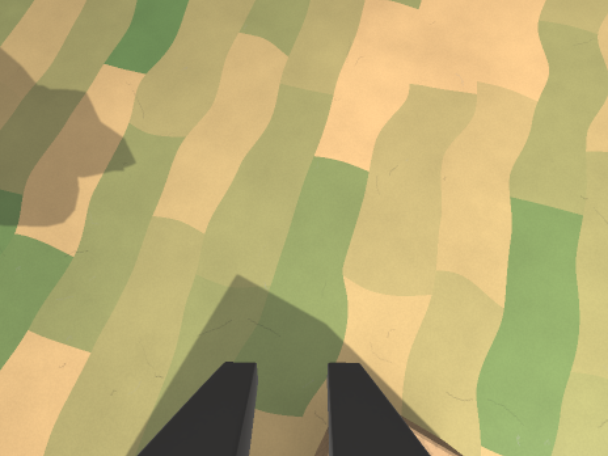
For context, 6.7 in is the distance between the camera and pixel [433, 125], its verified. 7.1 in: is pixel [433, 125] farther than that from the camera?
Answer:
No
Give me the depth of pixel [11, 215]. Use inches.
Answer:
The camera is 6.6 in from pixel [11, 215].
